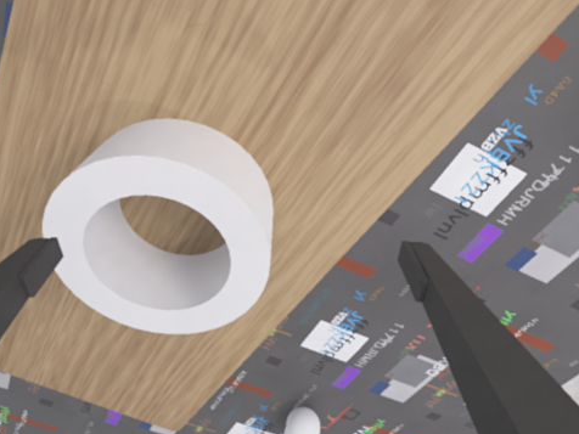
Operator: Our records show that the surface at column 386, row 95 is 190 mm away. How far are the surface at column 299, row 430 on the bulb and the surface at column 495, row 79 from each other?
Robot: 294 mm
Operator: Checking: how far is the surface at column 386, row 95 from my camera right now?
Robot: 190 mm
